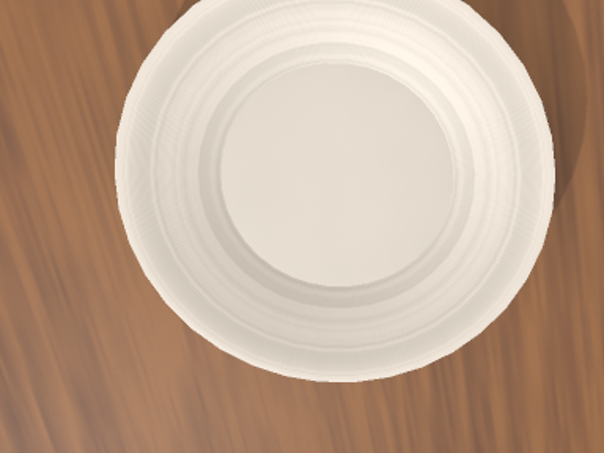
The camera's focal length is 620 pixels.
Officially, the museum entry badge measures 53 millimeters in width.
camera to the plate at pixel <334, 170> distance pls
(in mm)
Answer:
237
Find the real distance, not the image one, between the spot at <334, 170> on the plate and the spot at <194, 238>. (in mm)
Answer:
60
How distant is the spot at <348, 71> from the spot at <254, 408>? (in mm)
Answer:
155
